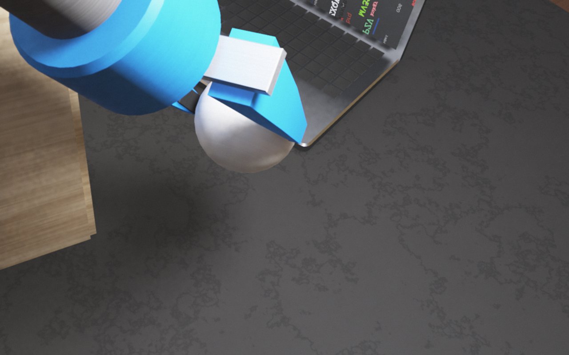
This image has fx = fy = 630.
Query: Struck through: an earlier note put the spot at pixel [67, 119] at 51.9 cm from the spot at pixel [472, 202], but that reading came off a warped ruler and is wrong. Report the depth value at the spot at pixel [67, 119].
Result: 43.3 cm
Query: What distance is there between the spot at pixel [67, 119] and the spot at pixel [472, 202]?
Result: 40.3 cm
